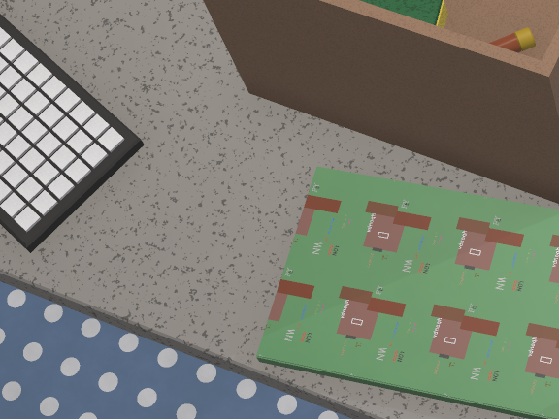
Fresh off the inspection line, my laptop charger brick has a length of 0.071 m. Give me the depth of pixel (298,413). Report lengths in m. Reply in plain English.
Estimated at 2.55 m.

